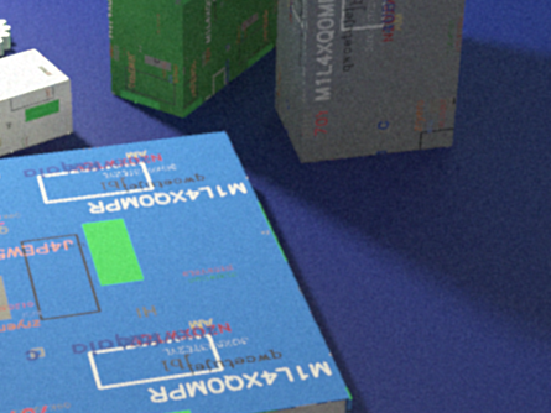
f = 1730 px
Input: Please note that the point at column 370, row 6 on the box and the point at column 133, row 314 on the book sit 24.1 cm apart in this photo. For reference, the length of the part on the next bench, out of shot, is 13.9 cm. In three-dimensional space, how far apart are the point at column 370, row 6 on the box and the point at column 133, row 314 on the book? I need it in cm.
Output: 24.1 cm
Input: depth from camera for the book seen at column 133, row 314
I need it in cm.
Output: 85.9 cm
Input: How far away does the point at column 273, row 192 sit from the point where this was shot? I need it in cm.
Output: 100.2 cm
